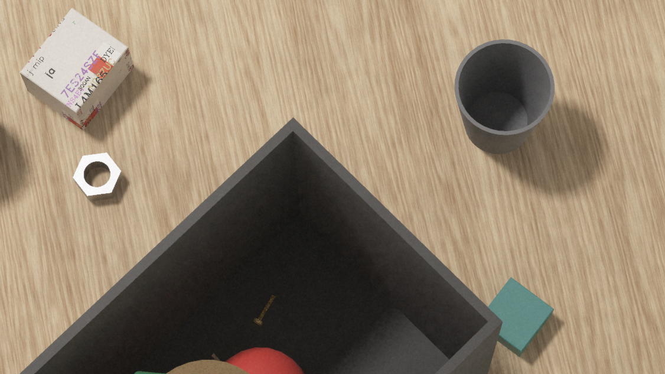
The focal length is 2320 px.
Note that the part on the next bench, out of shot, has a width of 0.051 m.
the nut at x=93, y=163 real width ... 0.03 m.
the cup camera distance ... 1.81 m.
